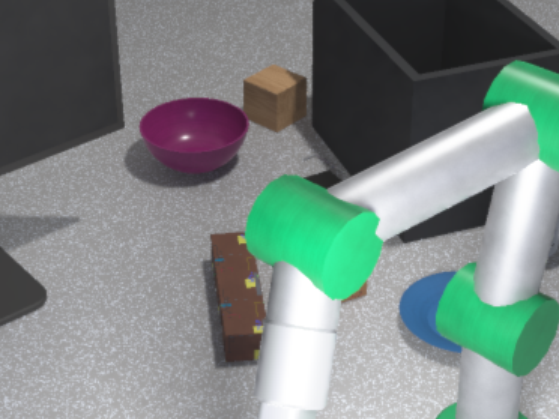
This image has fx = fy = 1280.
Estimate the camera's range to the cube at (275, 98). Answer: 1733mm
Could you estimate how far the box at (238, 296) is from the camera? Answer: 1399mm
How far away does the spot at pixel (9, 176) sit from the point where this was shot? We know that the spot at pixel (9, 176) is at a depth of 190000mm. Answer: That 190000mm doesn't fit this picture. I'd estimate 1672mm.
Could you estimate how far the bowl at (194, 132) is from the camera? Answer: 1736mm
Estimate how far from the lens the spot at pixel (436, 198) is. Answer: 1022mm
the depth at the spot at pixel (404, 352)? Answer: 1379mm
